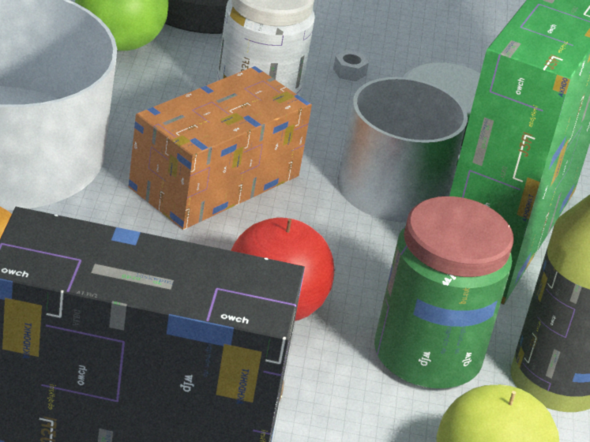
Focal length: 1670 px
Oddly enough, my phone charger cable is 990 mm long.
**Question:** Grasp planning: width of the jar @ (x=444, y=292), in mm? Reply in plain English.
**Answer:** About 76 mm.

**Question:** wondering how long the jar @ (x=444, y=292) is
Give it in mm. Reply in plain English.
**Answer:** It comes to about 132 mm.

